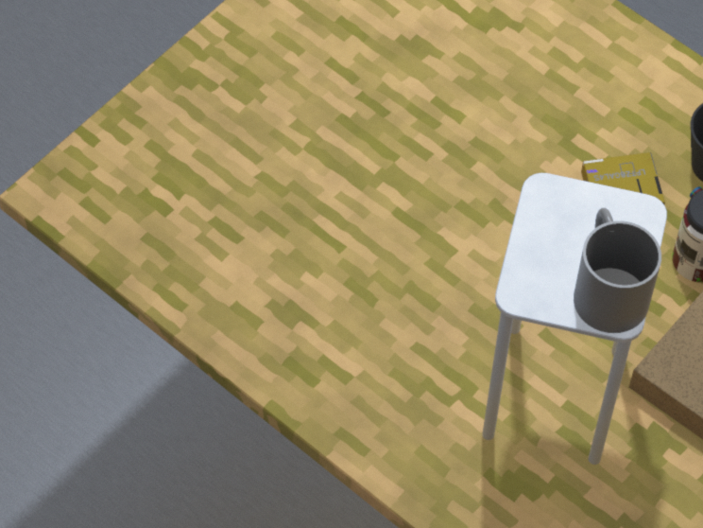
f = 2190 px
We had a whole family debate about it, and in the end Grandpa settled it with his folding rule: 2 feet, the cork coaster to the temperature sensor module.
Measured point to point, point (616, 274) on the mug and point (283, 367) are 1.6 feet apart.
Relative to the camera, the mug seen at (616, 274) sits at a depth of 7.5 feet.
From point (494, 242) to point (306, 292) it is 0.8 feet.
